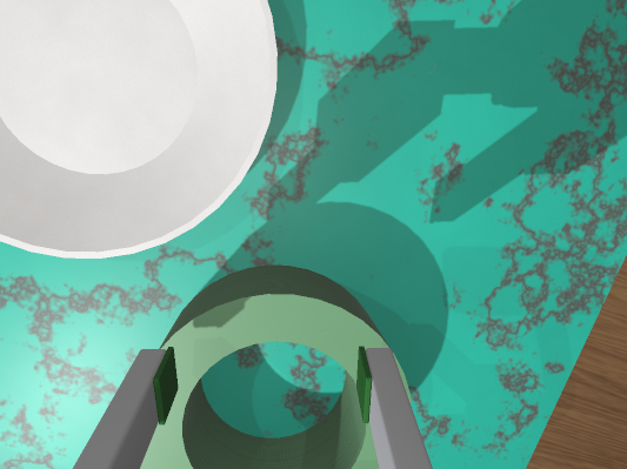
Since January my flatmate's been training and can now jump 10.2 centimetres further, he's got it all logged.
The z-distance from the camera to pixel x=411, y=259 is 22 centimetres.
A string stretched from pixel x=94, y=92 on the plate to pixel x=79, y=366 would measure 13.4 centimetres.
